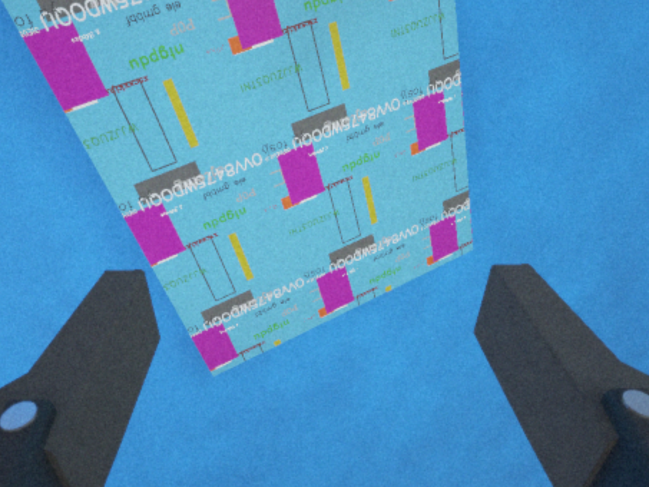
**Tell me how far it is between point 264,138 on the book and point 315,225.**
5 centimetres

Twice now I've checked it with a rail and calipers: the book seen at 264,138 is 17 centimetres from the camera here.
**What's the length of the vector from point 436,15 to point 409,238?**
10 centimetres

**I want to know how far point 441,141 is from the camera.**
21 centimetres

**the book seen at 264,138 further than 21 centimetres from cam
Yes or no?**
No

